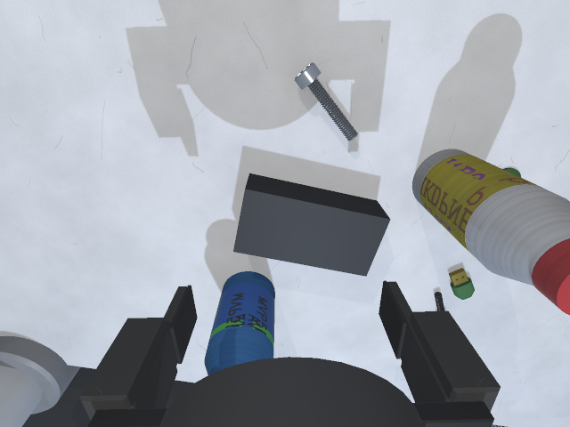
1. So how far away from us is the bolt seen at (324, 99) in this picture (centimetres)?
Estimated at 19 centimetres.
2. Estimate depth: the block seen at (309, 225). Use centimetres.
Close to 20.4 centimetres.
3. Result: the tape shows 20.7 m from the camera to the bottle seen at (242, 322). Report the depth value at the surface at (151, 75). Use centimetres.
About 19.3 centimetres.
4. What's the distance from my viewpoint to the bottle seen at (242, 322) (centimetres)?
Roughly 20.7 centimetres. The 20.7 m figure must have the wrong number or unit.
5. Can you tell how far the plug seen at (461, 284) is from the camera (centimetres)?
Roughly 25.8 centimetres from the viewpoint.
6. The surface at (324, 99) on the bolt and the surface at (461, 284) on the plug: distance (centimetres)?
19.3 centimetres or so.
